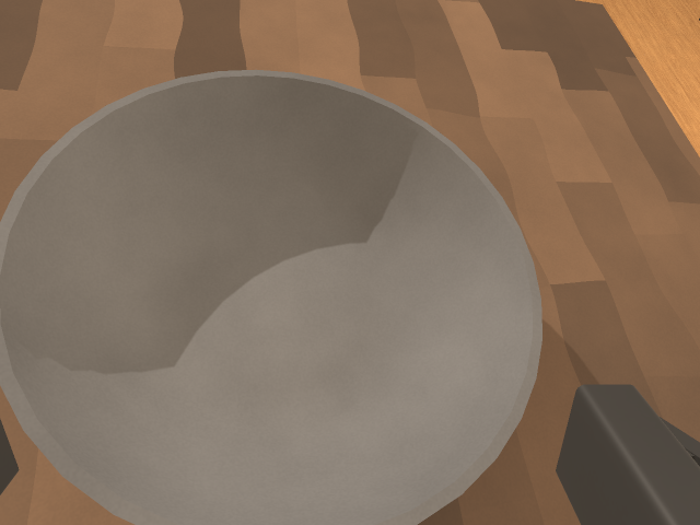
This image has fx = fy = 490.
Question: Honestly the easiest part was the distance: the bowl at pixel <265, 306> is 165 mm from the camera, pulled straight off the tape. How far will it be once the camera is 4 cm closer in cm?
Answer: 12.5 cm.

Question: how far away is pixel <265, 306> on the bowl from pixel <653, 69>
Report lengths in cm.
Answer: About 230.1 cm.

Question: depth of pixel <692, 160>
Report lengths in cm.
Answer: About 26.8 cm.

